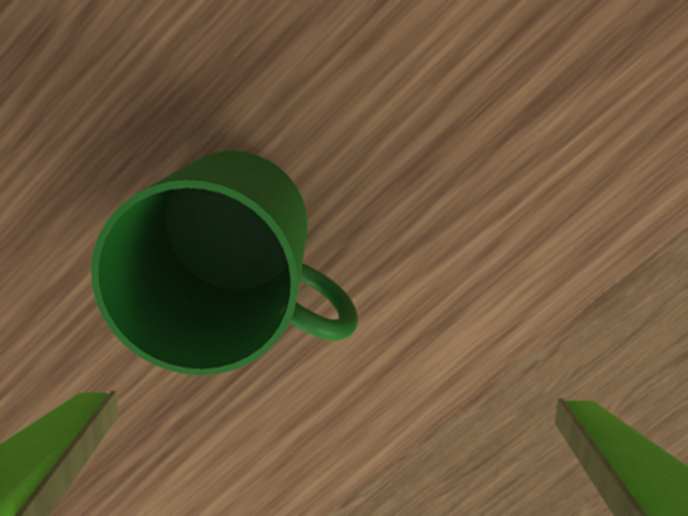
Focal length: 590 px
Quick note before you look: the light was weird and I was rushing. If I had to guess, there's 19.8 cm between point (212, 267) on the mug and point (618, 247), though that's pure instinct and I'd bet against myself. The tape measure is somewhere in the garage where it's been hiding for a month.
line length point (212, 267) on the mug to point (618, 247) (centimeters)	24.4
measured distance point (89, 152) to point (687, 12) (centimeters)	33.8
